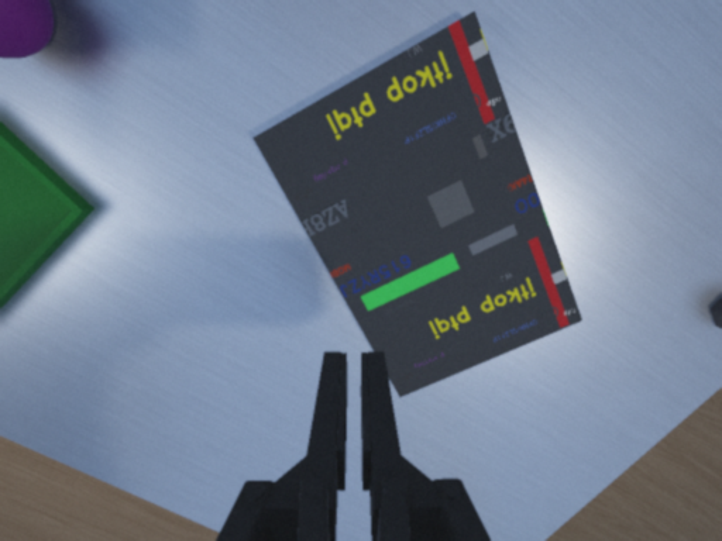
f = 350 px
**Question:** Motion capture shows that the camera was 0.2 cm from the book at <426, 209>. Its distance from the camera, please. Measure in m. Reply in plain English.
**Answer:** I think there's been a mix-up: it looks like 0.202 metres, not 0.2 cm.

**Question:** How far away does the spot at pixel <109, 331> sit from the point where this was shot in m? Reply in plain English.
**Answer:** Roughly 0.243 metres.

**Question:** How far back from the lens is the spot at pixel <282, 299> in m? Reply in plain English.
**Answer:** 0.235 metres from the camera.

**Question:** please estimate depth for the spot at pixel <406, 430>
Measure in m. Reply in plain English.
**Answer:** Roughly 0.269 metres.

